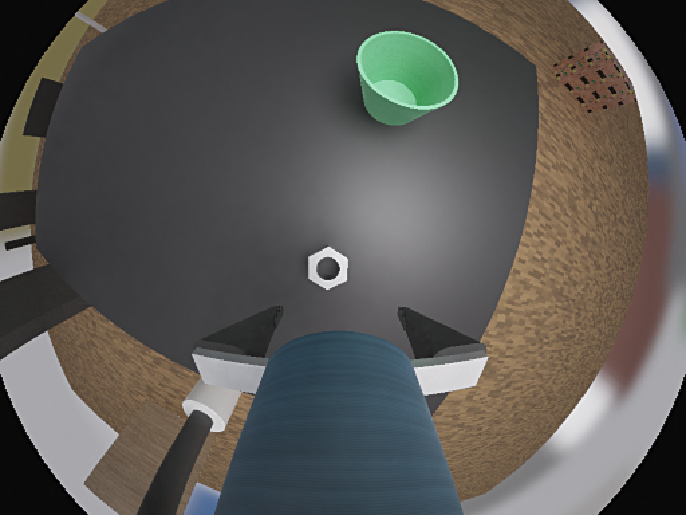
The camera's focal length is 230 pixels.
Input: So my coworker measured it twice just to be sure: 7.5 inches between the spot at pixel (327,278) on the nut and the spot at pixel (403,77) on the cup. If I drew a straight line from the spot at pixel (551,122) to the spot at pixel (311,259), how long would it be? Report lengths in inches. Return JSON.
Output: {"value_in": 57.7}
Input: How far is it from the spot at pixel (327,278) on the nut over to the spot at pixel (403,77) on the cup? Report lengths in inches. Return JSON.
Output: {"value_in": 7.5}
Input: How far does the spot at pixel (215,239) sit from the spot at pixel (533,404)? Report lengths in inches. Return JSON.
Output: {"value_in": 91.1}
